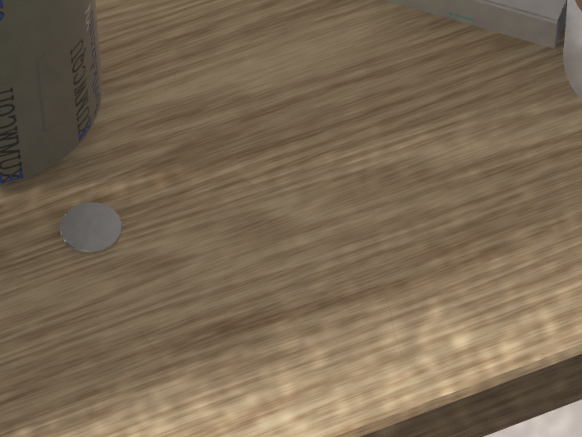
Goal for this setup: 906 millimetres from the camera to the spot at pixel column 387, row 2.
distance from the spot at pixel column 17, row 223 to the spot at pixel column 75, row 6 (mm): 78
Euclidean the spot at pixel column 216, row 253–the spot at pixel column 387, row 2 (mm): 115
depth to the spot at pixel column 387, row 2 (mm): 1170
